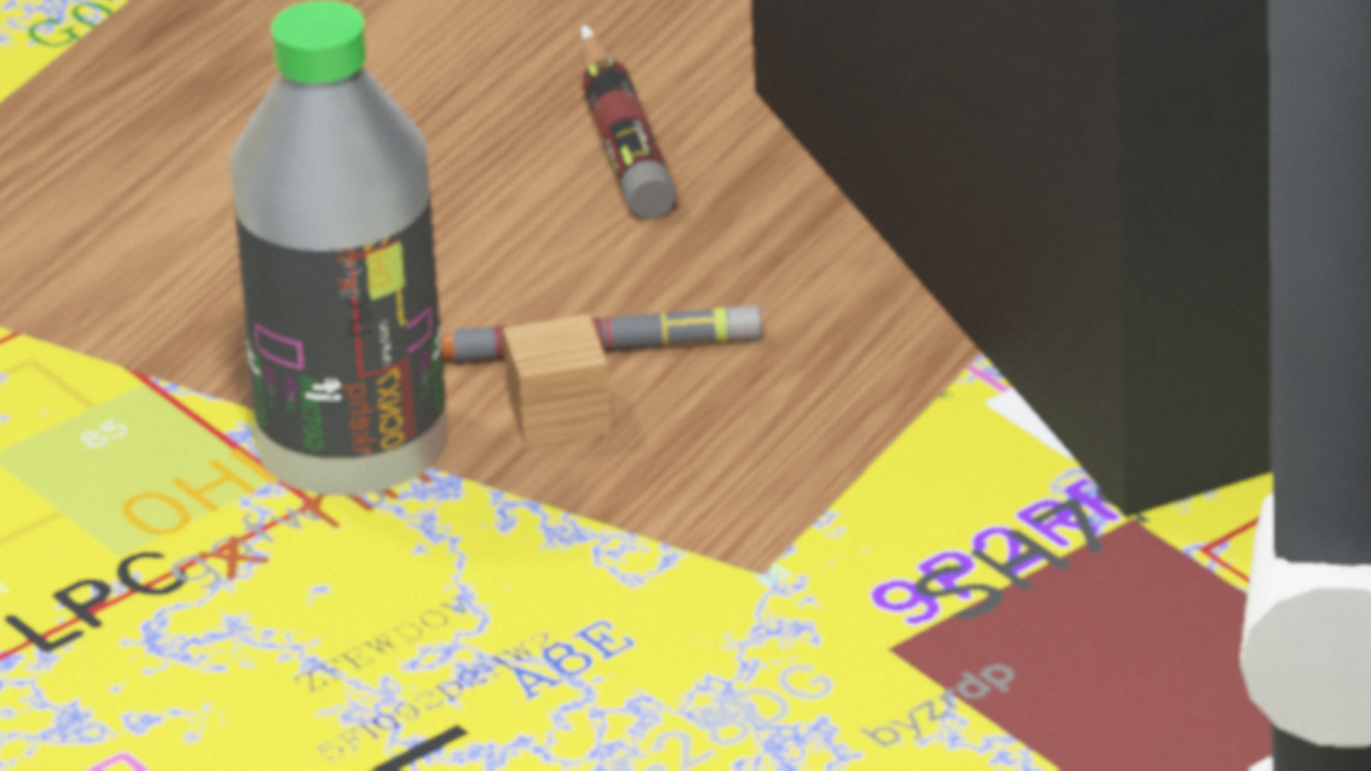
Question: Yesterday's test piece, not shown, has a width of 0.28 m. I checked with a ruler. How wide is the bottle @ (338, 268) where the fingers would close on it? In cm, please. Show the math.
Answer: Distance from the camera: about 228.8 cm
Edge pixels: (240, 256), (432, 240)
Apparent size = sqrt((432 - 240)^2 + (256 - 240)^2) = 193 px
Focal length: about 6920 px
Real size = distance from the camera * apparent size / focal length = 228.8 * 193 / 6920 = 6.4 cm
